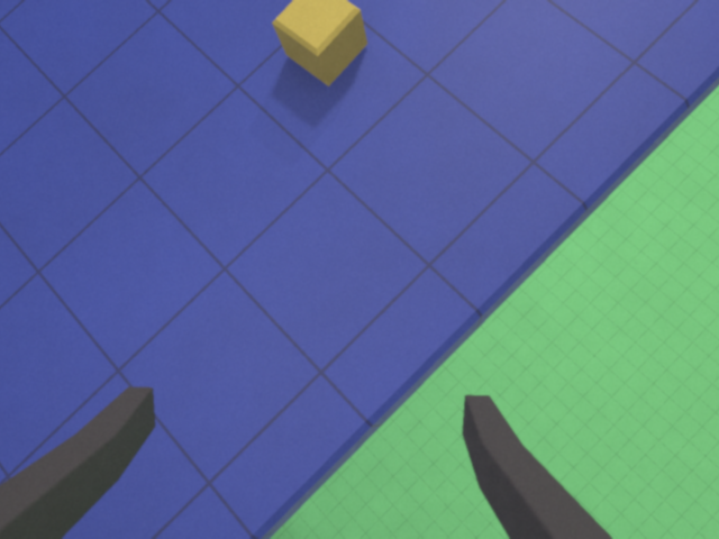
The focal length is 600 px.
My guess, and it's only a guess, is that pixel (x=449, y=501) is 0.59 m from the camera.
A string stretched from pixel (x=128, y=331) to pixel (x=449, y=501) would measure 0.737 m.
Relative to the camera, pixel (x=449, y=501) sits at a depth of 0.823 m.
